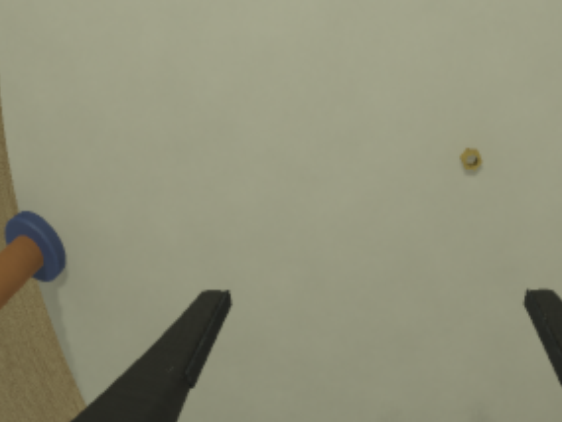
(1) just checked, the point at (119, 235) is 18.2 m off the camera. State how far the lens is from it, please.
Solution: 18.2 m can't be right. It looks like about 18.2 inches.
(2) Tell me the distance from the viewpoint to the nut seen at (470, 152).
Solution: 13 inches.
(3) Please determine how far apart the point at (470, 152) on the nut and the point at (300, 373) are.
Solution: 13 inches.
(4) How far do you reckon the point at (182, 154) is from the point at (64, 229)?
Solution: 7.9 inches.
